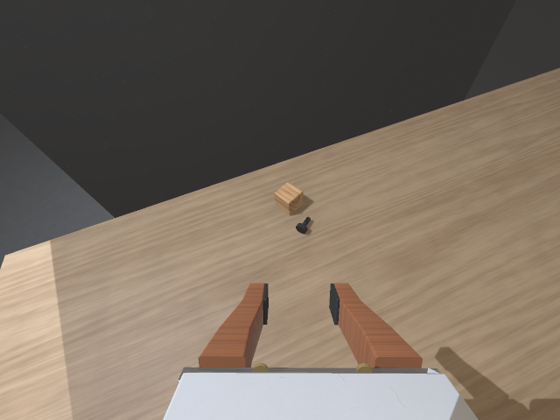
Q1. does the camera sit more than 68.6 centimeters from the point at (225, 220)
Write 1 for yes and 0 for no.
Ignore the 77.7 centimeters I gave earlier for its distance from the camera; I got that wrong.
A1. 0

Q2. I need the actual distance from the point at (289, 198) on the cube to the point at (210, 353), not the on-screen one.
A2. 34 centimeters

